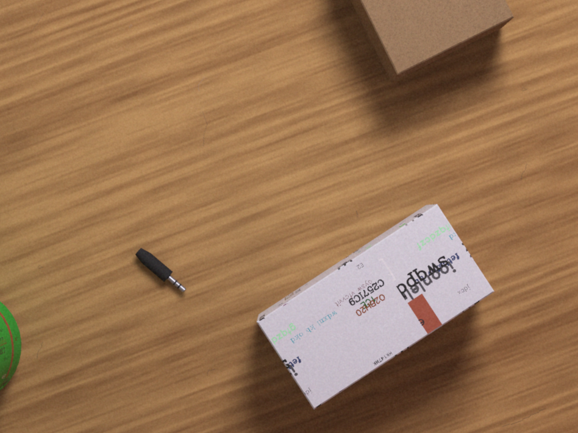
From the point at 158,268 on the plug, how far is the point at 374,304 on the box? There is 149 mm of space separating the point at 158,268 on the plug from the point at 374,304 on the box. 149 mm.
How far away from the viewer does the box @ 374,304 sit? 962 mm.
